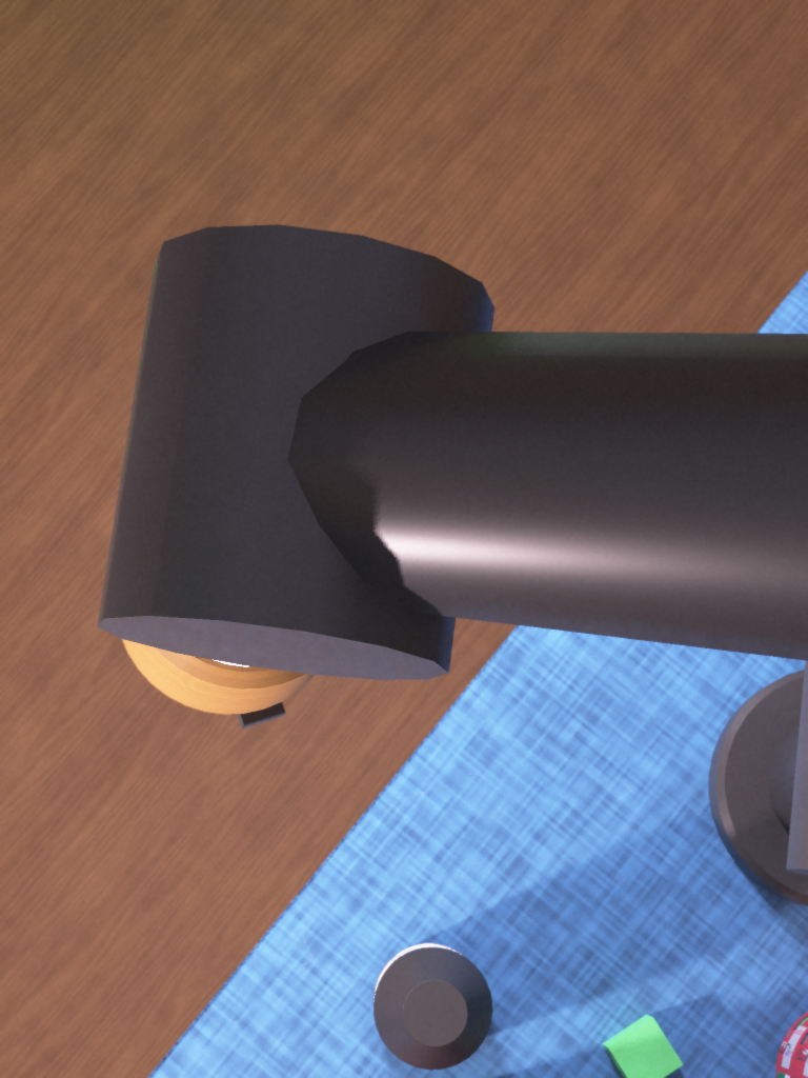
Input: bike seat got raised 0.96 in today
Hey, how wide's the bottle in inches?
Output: 2.3 in
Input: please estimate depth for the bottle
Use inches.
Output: 36.7 in
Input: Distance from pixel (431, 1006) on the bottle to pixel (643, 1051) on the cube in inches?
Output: 7 in
